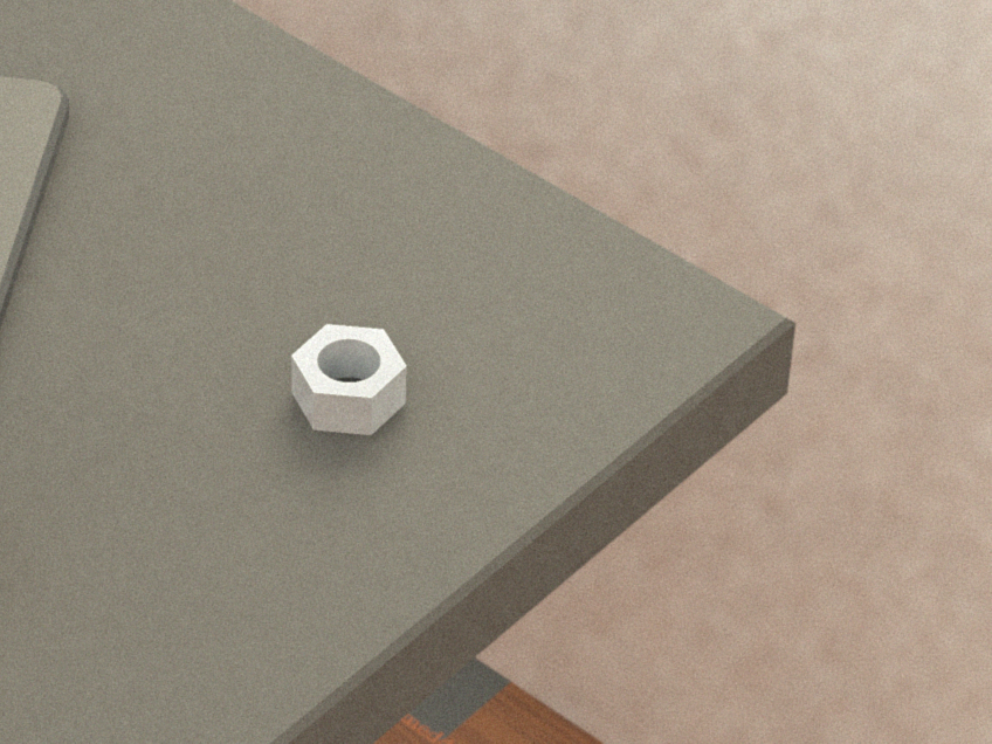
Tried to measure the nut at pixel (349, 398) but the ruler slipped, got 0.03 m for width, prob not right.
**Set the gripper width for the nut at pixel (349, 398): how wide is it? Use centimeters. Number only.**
2.9

